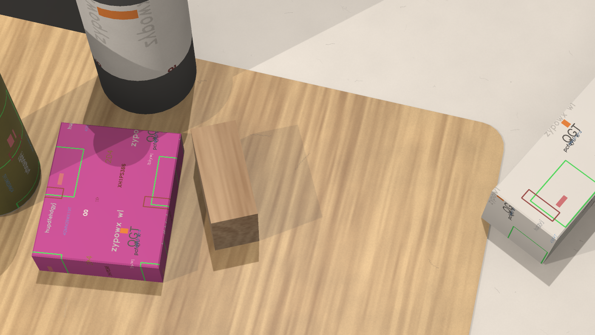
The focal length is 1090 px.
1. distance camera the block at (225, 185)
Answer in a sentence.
The distance from the camera to the block at (225, 185) is 0.6m.
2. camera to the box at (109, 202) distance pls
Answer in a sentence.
The distance from the camera to the box at (109, 202) is 0.611m.
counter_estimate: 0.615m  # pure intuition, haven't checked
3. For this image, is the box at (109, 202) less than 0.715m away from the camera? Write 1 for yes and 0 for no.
1
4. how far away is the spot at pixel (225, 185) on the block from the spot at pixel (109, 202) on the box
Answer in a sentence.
Measured point to point, the spot at pixel (109, 202) on the box and the spot at pixel (225, 185) on the block are 0.068m apart.
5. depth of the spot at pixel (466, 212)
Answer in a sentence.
The distance between the lens and the spot at pixel (466, 212) is 0.638m.
